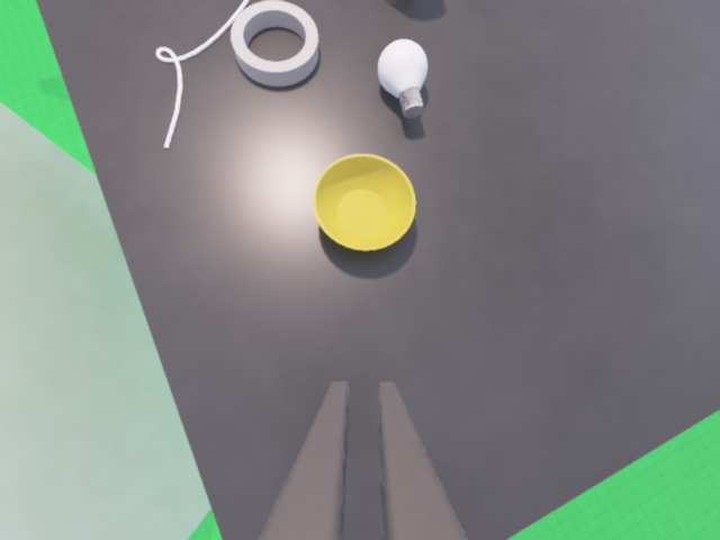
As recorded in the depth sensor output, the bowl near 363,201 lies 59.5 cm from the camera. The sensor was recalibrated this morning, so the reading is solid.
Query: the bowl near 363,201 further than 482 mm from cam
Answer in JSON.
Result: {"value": true}
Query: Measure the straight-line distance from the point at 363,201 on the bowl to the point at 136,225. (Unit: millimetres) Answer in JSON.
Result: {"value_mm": 353}
